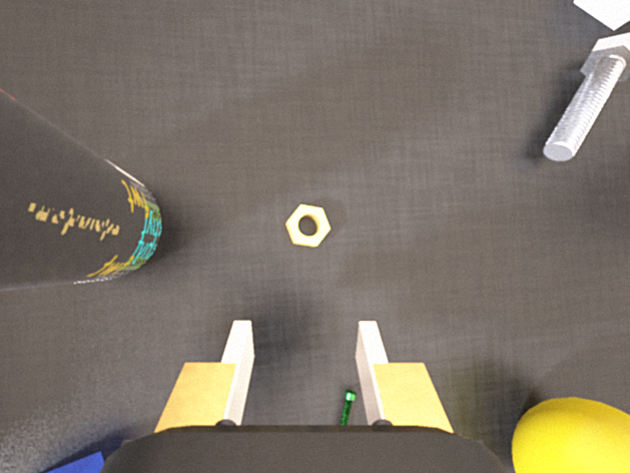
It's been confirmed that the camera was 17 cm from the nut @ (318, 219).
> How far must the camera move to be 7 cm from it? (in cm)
Going by the figure you gave, it's 10 cm.
